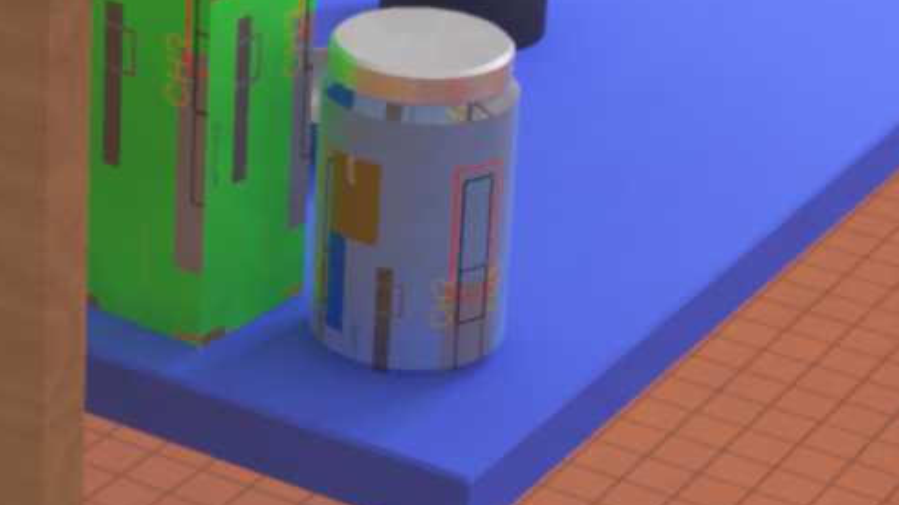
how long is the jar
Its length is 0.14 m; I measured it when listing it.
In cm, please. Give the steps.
Actual size = 14.0 cm (your figure)
Answer: 14.0 cm
